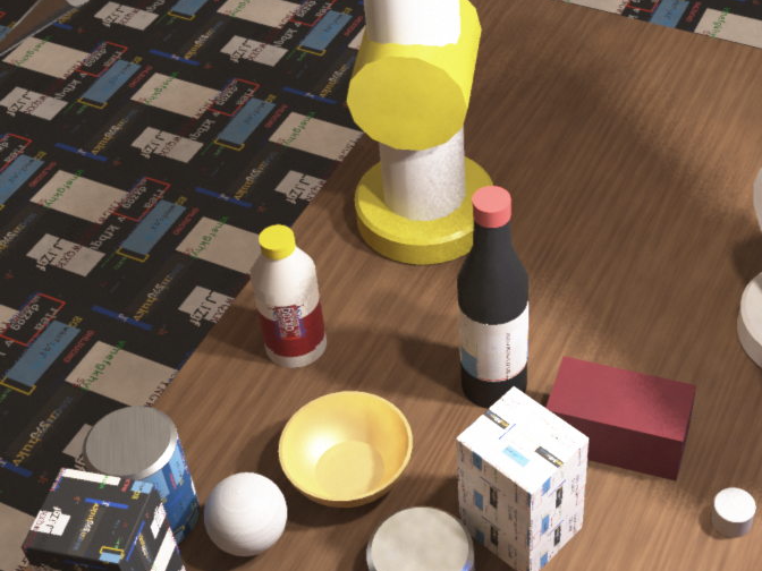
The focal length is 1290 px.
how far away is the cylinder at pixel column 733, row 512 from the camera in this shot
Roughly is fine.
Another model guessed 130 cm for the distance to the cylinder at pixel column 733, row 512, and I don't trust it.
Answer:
105 cm
